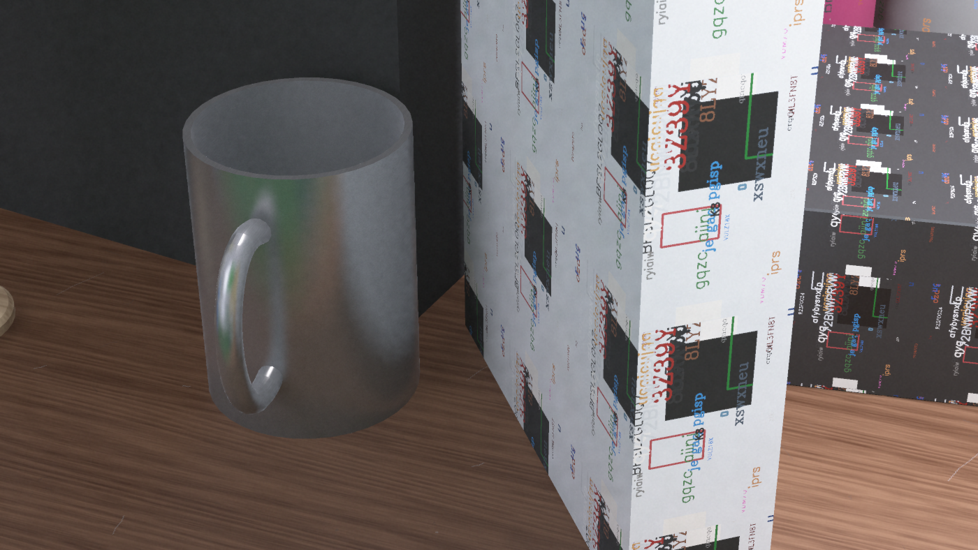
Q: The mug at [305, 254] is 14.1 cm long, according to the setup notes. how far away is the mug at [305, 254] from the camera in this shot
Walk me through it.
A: Actual span ≈ 14.1 cm (your figure)
Edge pixels: (296, 78), (308, 438)
Span in the image = √((308 − 296)² + (438 − 78)²) = 360 px
Focal length ≈ 1780 px
Depth = focal length × actual span / span in the image = 1780 × 14.1 / 360 = 69.7 cm
